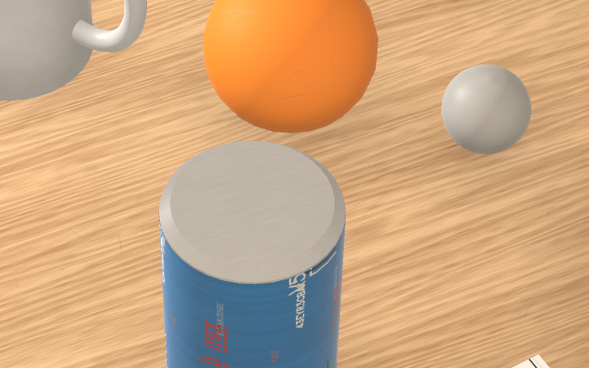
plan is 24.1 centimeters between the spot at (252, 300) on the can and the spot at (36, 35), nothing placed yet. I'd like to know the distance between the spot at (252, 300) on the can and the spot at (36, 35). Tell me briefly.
About 23.6 centimeters, straight-line.
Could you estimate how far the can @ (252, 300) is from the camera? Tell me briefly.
I'd estimate 65.4 centimeters.
